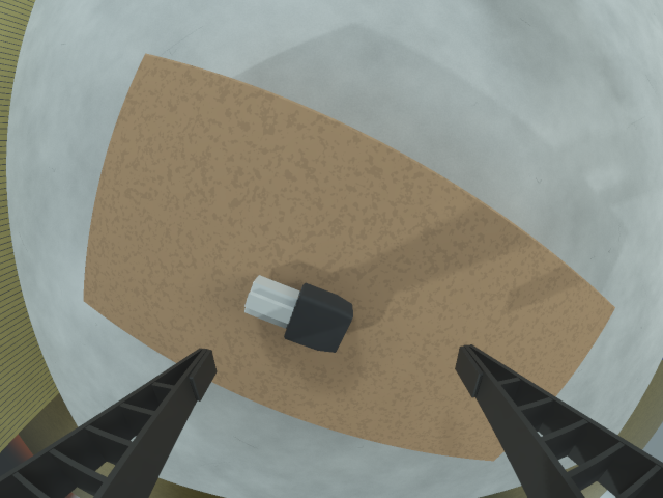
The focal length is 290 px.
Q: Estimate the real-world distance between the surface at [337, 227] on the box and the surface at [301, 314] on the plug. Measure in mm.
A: 29 mm.
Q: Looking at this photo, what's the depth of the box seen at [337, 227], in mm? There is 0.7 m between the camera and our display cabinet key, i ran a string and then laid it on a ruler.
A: 92 mm.
